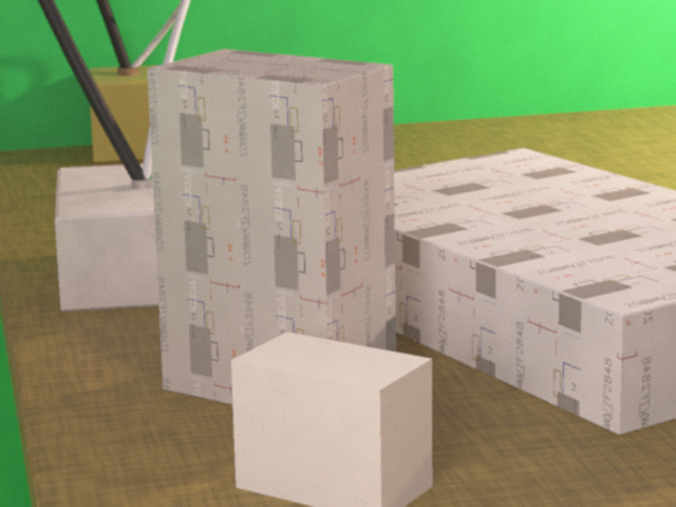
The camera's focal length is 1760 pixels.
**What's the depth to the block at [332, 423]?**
Approximately 71.3 cm.

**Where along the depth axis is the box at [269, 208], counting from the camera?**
Approximately 80 cm.

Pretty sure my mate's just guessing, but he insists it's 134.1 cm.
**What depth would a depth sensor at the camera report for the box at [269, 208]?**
Approximately 80 cm.

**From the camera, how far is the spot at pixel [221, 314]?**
Approximately 83.2 cm.

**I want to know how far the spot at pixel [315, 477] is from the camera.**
Approximately 72.5 cm.

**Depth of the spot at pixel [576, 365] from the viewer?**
Approximately 81.4 cm.

